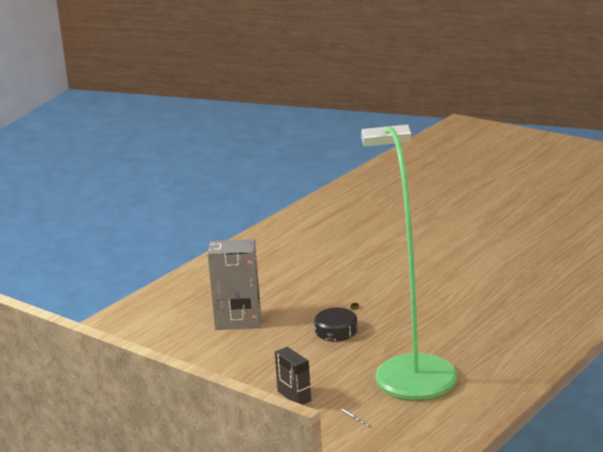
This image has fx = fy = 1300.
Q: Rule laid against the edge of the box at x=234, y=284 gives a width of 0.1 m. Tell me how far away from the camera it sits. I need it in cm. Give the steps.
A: Physical size = 10.0 cm (as stated)
Edges: (211, 286), (258, 282)
Size in the image = sqrt((258 - 211)**2 + (286 - 282)**2) = 47 px
Depth = focal length * physical size / size in the image = 1300 * 10.0 / 47 = 276.6 cm
